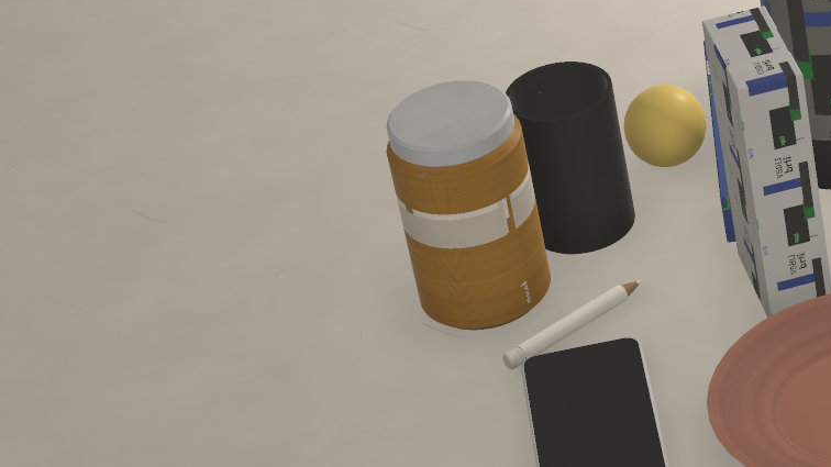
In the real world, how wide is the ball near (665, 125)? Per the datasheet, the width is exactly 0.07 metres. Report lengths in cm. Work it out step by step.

True size ≈ 7.0 cm (your figure)
There's nothing to calculate: the width is 7.0 cm.
